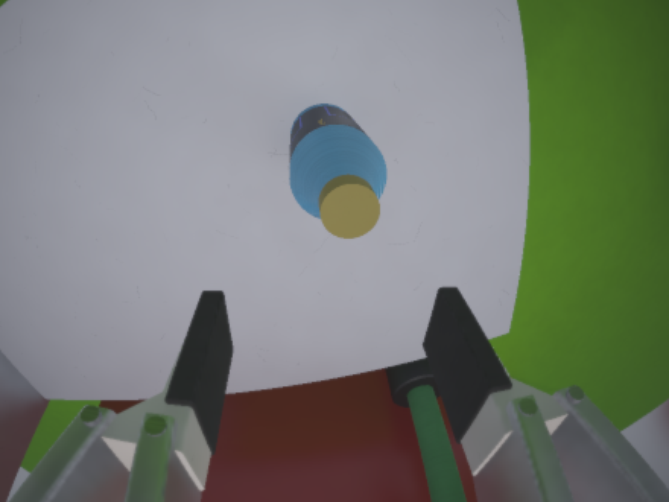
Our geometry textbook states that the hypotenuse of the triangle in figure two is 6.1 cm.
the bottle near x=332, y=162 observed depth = 18.1 cm
